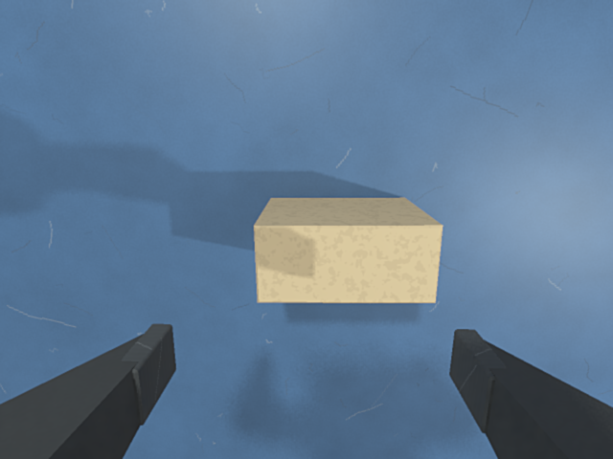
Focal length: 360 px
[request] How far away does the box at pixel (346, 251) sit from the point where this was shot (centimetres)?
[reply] 13.8 cm.
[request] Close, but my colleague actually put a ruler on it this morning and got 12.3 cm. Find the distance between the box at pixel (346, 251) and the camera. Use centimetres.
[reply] 12.3 cm, as you mentioned.
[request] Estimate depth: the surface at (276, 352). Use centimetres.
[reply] Depth: 19.4 cm.
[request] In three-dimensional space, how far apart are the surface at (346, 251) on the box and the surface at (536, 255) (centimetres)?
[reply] 11.3 cm
